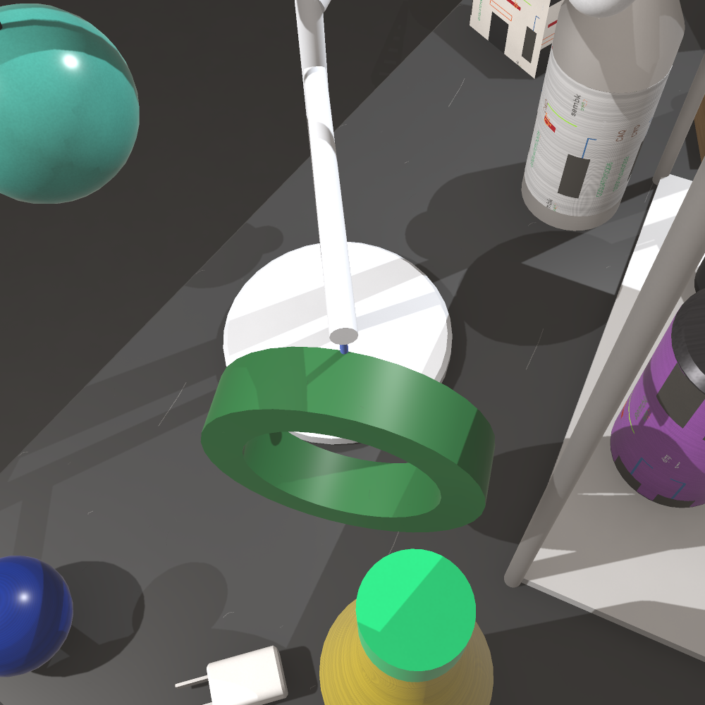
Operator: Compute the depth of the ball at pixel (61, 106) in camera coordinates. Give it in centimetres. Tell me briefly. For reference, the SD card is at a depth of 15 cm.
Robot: Close to 26.7 cm.
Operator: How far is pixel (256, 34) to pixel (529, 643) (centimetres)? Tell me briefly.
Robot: Roughly 164.9 cm.
